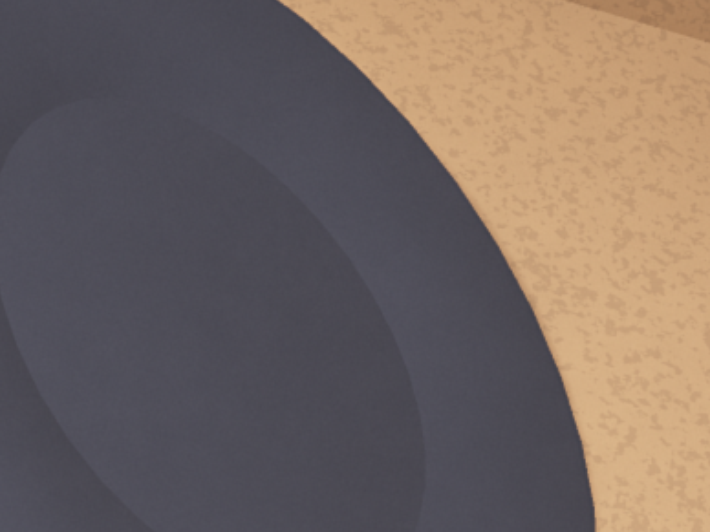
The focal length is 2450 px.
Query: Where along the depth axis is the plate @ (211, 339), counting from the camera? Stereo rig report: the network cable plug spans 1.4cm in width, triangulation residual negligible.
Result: 56.7cm
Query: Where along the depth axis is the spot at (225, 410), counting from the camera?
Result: 55.7cm
